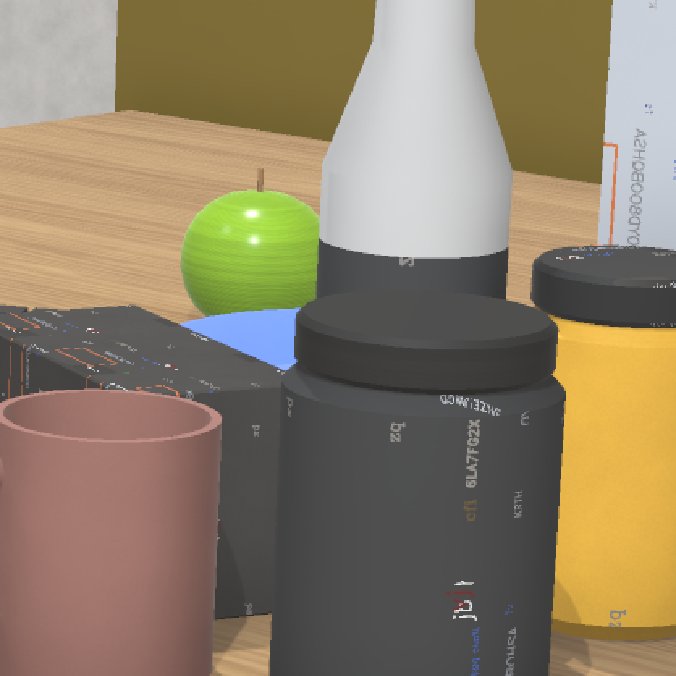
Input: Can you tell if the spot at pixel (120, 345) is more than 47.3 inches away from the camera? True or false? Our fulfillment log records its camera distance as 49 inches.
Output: true
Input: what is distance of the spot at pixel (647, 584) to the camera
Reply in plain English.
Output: 46.9 inches.
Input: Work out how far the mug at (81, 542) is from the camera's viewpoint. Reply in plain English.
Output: 43.4 inches from the camera.
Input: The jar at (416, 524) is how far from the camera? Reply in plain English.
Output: The camera is 41.2 inches from the jar at (416, 524).
